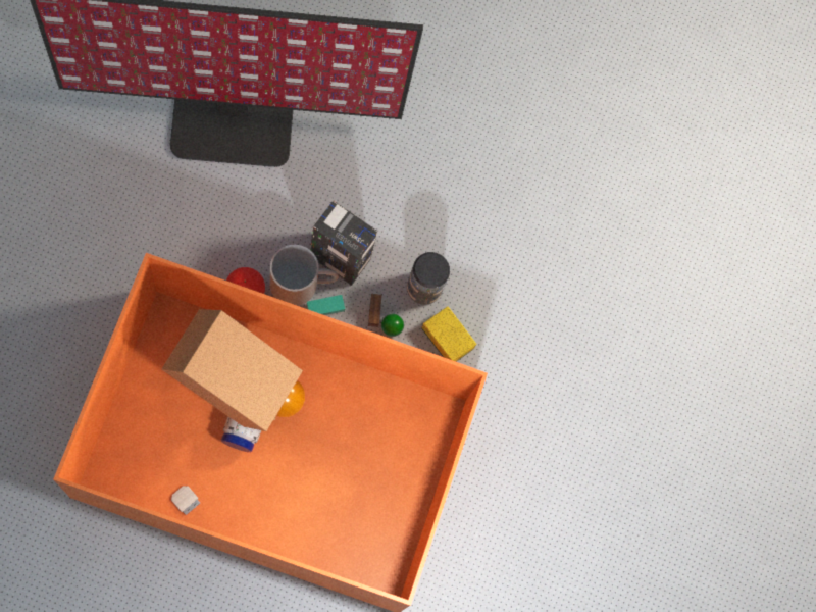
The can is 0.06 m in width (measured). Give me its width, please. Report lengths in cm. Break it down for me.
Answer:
True span = 6.0 cm (your figure)
There's nothing to calculate: the width is 6.0 cm.
